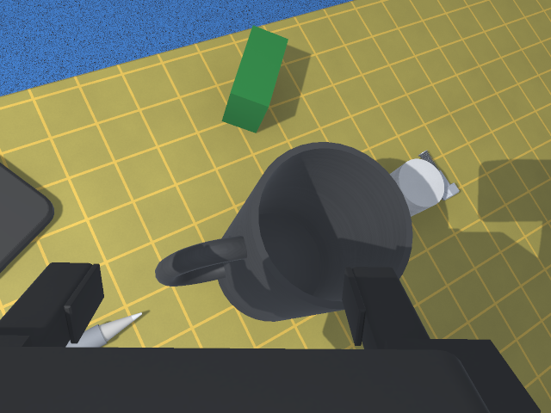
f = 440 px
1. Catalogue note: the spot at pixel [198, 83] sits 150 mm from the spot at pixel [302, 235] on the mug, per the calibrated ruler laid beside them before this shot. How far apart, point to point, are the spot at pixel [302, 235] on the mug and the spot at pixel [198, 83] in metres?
0.15 m
